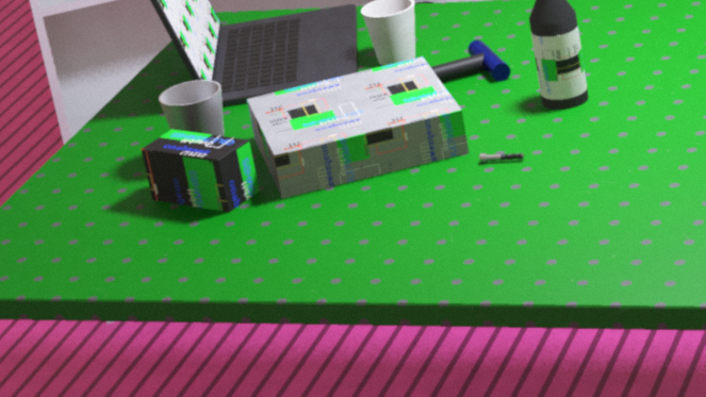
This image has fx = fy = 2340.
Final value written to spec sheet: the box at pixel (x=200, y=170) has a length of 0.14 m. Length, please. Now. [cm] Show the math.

Actual size = 14.0 cm (your figure)
No estimate is needed, so the answer is 14.0 cm.
